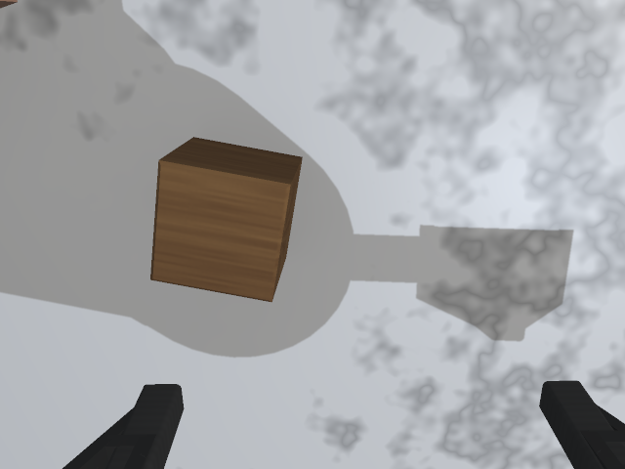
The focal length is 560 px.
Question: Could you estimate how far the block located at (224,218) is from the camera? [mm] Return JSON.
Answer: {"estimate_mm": 119}

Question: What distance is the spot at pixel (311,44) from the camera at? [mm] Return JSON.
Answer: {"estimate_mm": 132}

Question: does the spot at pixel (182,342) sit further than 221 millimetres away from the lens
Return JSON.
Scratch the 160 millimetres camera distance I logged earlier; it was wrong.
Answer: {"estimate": false}

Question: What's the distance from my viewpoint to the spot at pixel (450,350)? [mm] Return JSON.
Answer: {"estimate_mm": 158}

